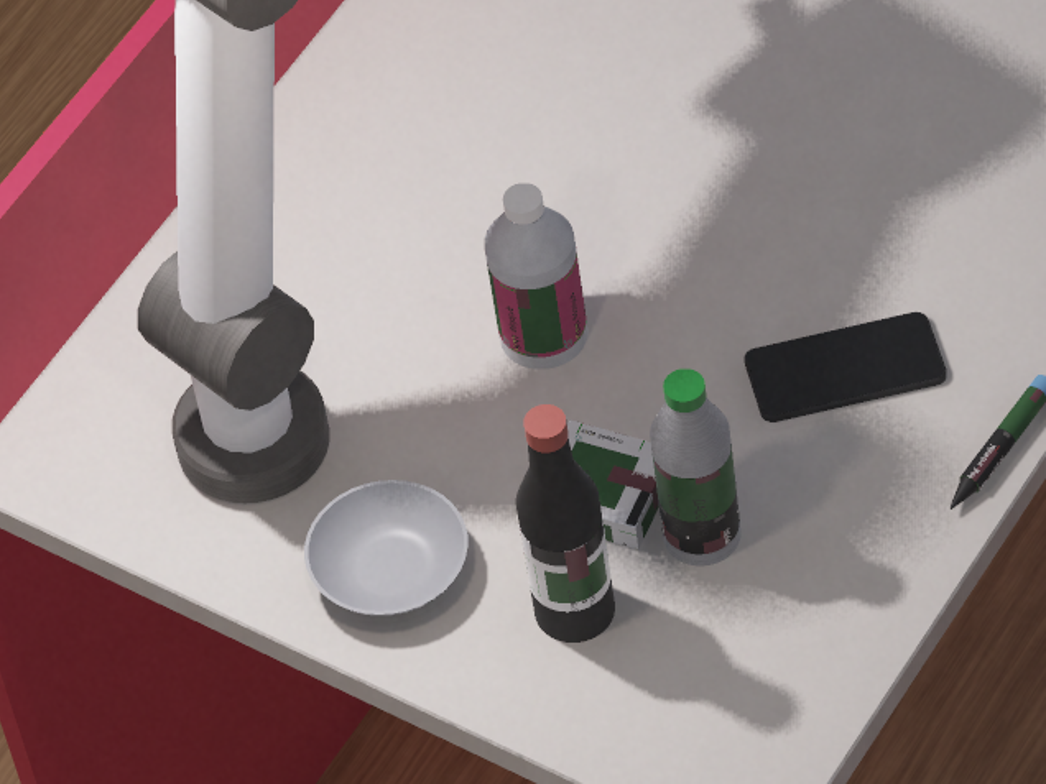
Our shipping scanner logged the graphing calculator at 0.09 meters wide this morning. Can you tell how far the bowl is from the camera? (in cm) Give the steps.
Physical size ≈ 12.1 cm
Opposite edges: (305, 548), (466, 548)
Size in the image = 466 − 305 = 161 px
Focal length ≈ 4580 px
Distance = focal length × physical size ÷ size in the image = 4580 × 12.1 ÷ 161 = 344.2 cm
